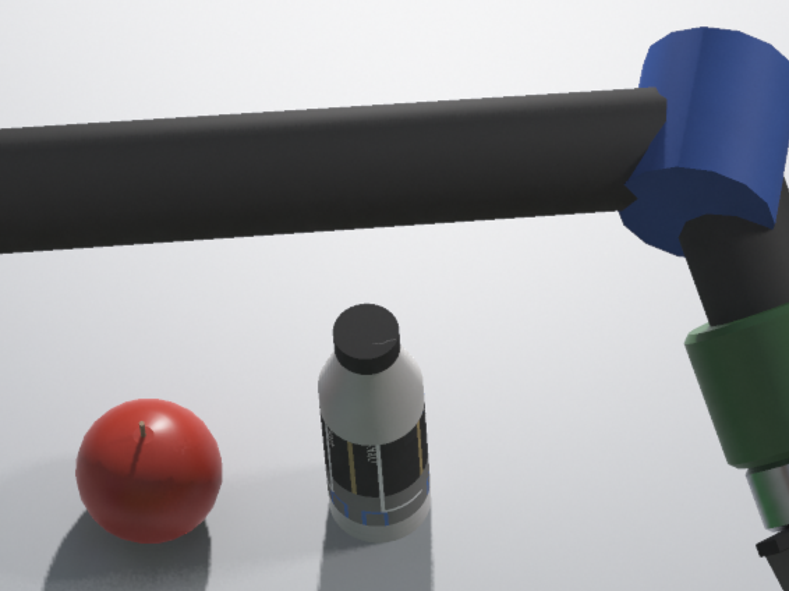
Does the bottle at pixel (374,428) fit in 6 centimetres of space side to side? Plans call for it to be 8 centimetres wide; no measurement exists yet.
Yes

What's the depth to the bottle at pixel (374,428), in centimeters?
About 235 centimetres

